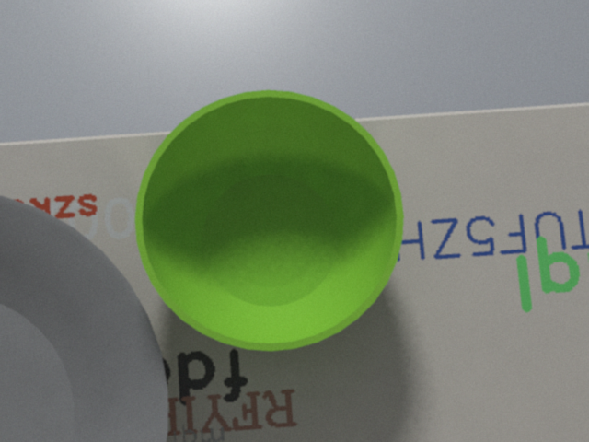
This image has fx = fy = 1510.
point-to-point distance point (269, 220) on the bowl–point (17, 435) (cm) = 14.2
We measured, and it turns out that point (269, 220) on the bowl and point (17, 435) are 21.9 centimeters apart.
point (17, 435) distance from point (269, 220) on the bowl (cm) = 21.9
